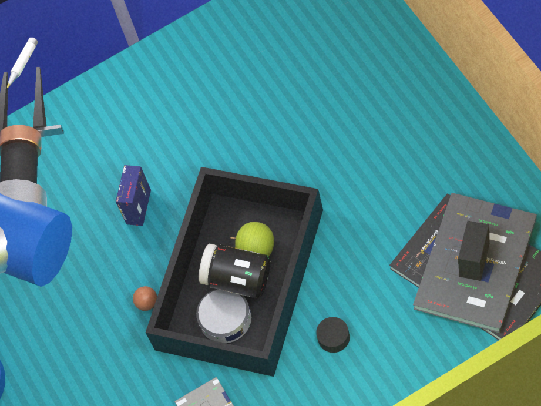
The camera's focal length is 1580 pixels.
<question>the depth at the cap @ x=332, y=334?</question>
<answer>2.47m</answer>
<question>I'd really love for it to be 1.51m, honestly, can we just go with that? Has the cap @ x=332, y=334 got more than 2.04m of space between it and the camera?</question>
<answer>yes</answer>
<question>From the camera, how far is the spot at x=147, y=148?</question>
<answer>2.7m</answer>
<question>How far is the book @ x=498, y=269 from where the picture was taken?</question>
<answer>2.48m</answer>
